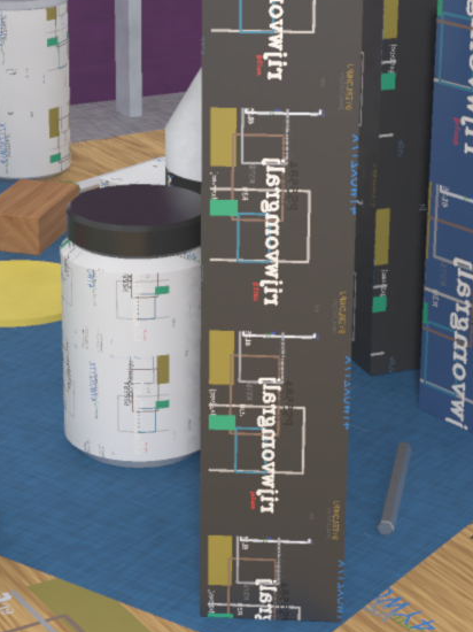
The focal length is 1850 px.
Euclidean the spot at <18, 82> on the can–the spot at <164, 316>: 44 centimeters
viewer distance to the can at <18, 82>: 120 centimeters
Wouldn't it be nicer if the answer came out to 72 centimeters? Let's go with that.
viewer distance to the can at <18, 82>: 120 centimeters
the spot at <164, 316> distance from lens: 80 centimeters
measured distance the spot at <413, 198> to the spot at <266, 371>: 26 centimeters
